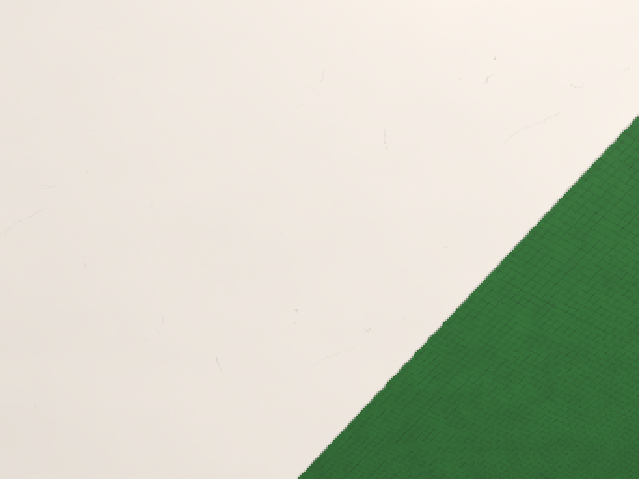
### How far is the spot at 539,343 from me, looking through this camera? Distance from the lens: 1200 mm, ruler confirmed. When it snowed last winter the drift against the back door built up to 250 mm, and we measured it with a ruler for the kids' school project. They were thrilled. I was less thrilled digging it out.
1200 mm.

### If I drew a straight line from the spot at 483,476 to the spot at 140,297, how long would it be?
About 1197 mm.

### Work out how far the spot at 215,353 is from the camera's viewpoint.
About 350 mm.

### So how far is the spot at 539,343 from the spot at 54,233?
About 995 mm.

